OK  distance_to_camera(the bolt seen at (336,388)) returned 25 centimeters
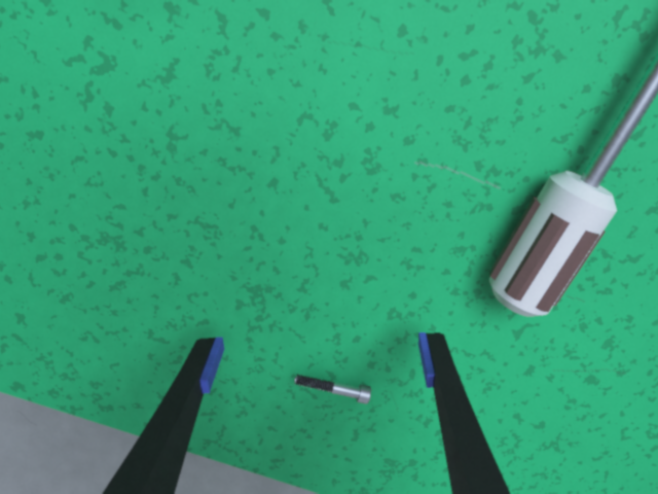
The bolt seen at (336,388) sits 25 centimeters from the camera.
